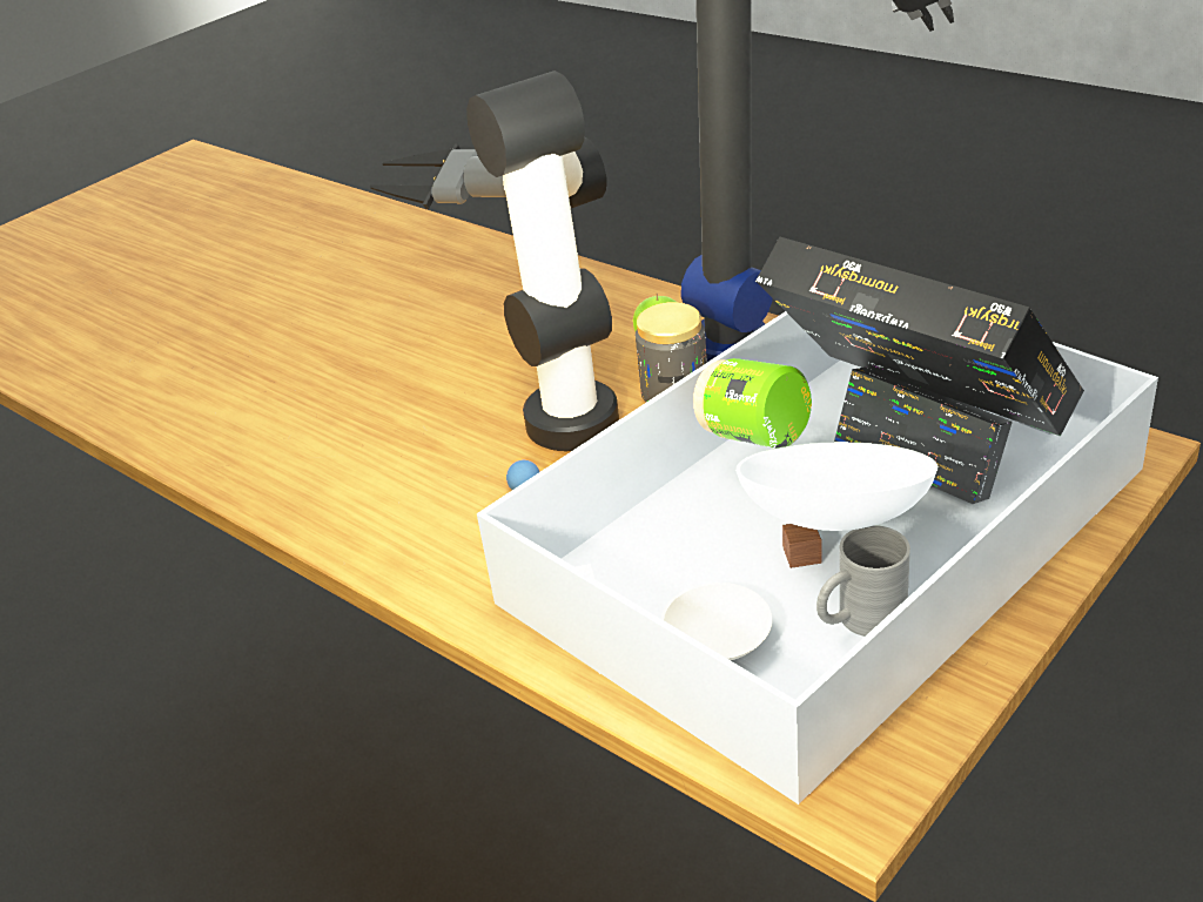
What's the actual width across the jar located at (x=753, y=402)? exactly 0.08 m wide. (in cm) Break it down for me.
Real size = 8.0 cm, as given
Answer: 8.0 cm
